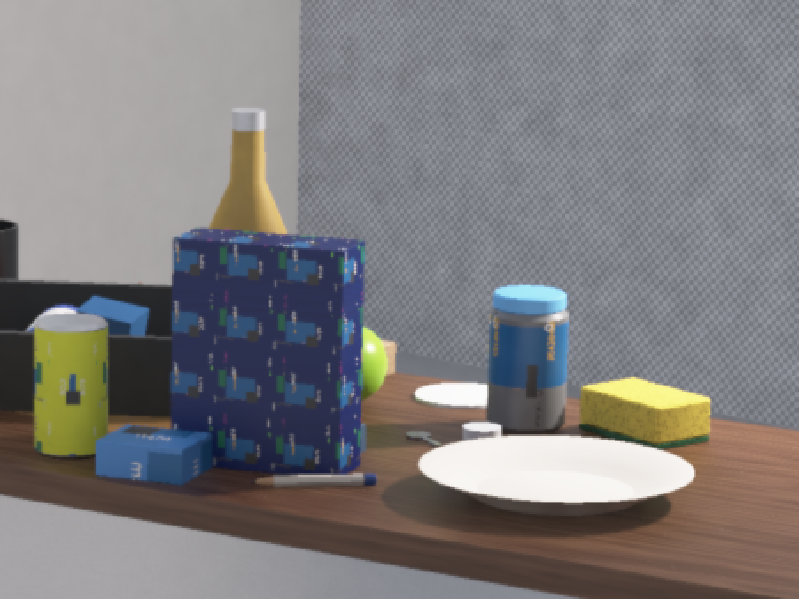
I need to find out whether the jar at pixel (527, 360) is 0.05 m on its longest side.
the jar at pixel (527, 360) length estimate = 0.14 m
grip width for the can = 0.06 m
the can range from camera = 3.22 m
